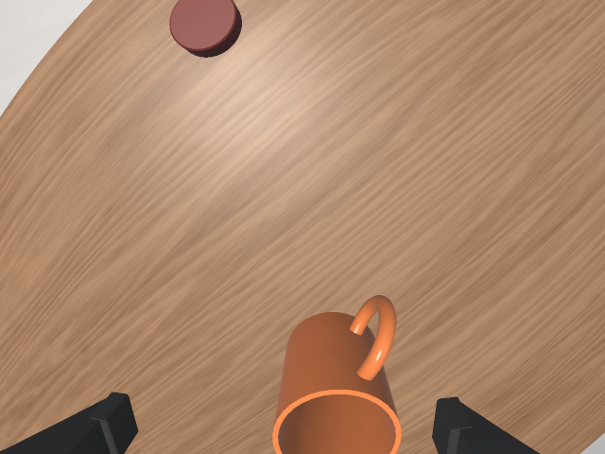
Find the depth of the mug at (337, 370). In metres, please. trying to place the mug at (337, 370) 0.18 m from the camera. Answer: 0.21 m
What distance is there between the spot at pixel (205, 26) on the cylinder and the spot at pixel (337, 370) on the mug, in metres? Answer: 0.23 m
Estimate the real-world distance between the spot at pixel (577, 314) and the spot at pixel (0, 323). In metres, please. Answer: 0.53 m
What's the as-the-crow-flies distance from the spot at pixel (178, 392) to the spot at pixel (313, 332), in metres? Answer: 0.14 m
